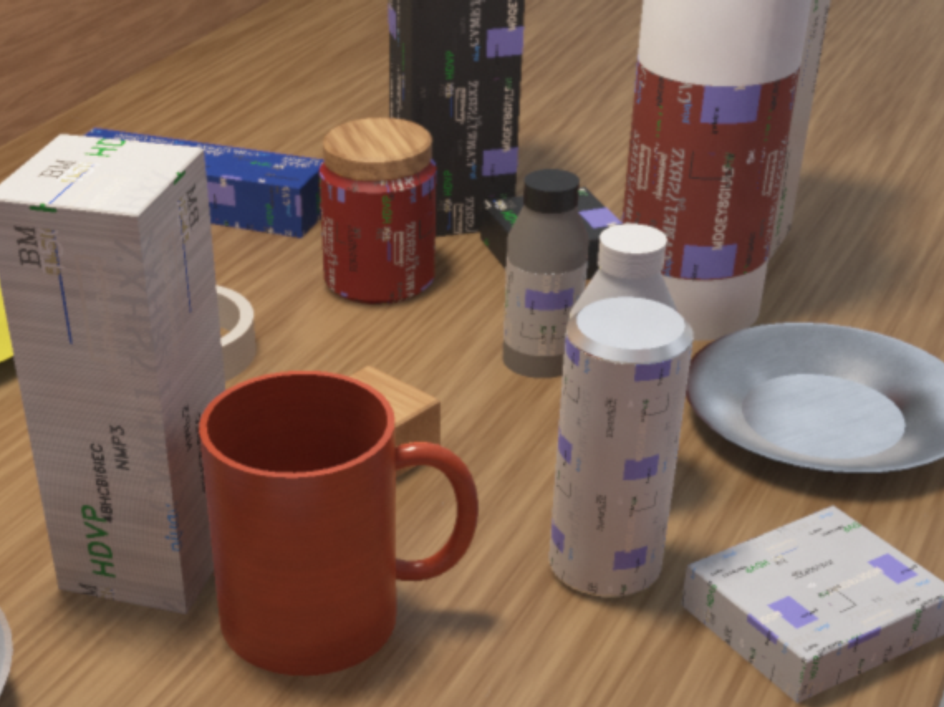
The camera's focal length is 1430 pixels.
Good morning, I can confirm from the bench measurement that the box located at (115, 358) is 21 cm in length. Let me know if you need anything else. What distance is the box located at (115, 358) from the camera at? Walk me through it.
Actual span = 21.0 cm (given)
Opposite edges: (90, 138), (132, 603)
Apparent span = √((132 - 90)² + (603 - 138)²) = 467 px
Distance = focal length · actual span / apparent span = 1430 · 21.0 / 467 = 64.3 cm
